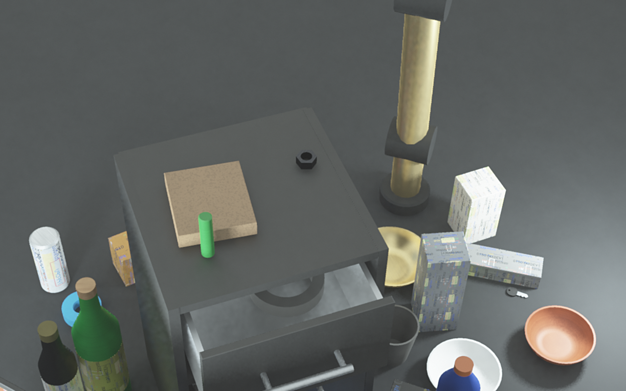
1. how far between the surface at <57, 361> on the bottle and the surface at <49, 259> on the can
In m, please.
0.28 m
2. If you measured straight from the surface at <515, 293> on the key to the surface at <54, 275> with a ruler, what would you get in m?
0.85 m
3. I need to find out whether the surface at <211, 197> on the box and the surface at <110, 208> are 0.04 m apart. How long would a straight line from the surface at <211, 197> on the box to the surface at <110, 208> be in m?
0.74 m
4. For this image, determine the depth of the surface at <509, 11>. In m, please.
2.56 m
